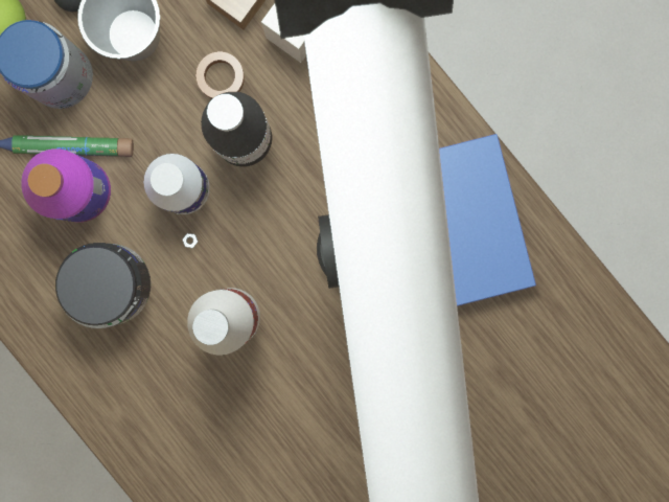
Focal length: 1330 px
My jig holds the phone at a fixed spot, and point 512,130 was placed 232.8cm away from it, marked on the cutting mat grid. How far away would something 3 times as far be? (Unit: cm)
698.4cm

